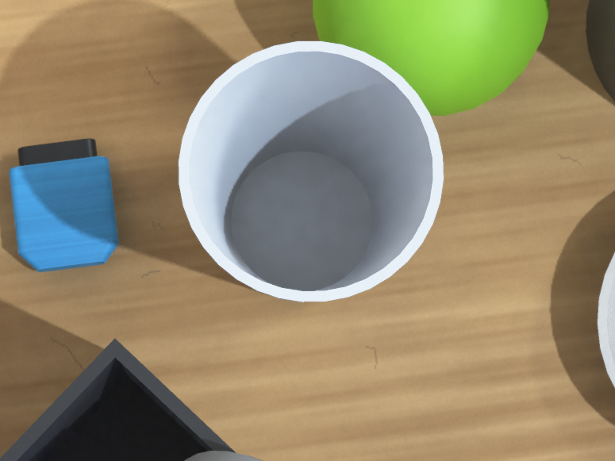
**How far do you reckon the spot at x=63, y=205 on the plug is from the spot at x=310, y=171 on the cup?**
That's roughly 82 millimetres.

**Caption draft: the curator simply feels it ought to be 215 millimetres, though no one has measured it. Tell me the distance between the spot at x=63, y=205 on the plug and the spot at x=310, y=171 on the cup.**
I get 82 millimetres.

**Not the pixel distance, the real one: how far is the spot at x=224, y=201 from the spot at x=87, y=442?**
Around 90 millimetres, point to point.

